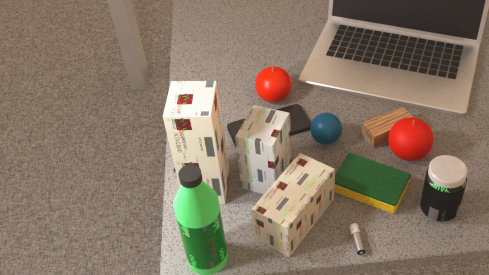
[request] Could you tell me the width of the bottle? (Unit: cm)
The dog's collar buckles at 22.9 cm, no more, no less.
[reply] roughly 6 cm
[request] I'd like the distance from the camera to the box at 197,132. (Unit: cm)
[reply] roughly 90.4 cm
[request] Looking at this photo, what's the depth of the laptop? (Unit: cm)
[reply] roughly 131.9 cm
